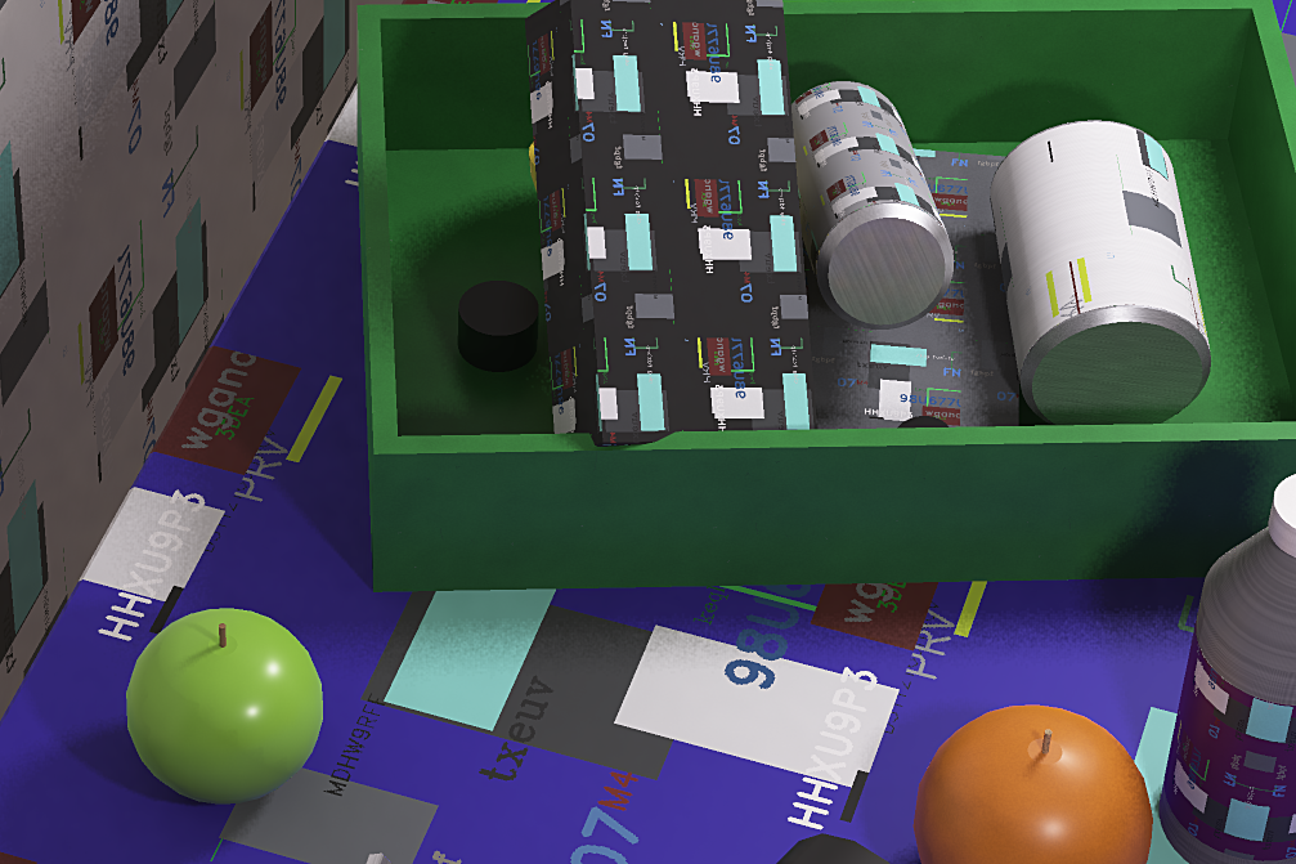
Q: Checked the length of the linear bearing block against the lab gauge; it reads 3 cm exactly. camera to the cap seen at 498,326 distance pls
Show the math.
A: Physical size ~ 3.1 cm
Edges: (458, 326), (537, 326)
Size in pixels = 537 - 458 = 79 px
Focal length ~ 4350 px
Depth = focal length * physical size / size in pixels = 4350 * 3.1 / 79 = 170.7 cm
